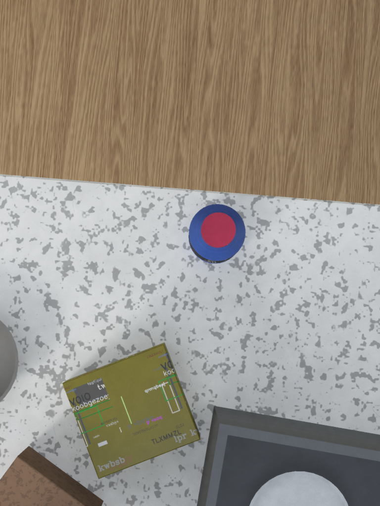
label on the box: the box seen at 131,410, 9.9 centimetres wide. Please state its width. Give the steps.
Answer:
True size = 9.9 cm (your figure)
There's nothing to calculate: the width is 9.9 cm.
